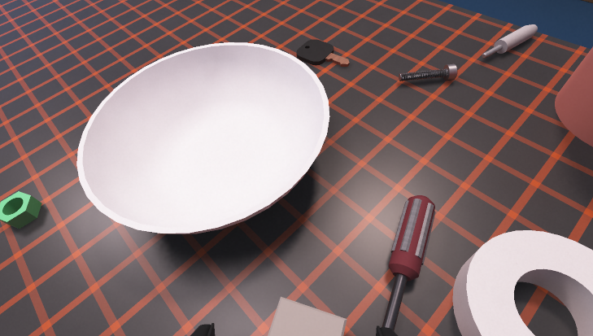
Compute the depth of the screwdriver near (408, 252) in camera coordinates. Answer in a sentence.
It's 6.1 inches away.
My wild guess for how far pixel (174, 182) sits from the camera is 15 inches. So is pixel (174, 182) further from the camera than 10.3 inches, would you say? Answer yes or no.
no
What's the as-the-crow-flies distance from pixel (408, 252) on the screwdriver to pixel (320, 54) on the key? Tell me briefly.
Around 7 inches, point to point.
